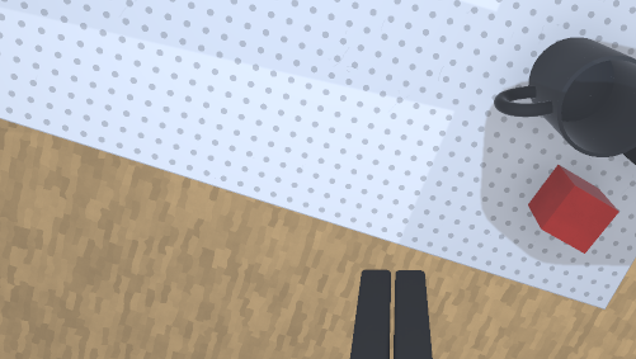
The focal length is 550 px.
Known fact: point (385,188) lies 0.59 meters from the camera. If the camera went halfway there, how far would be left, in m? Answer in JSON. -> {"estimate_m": 0.295}
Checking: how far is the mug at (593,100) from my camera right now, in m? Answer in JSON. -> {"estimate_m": 0.519}
